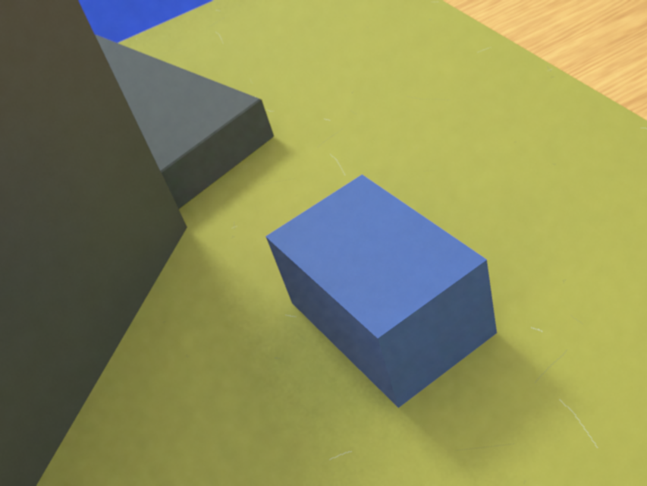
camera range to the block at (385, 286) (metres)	0.27
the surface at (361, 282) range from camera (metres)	0.28
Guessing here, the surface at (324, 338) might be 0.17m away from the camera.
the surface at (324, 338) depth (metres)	0.31
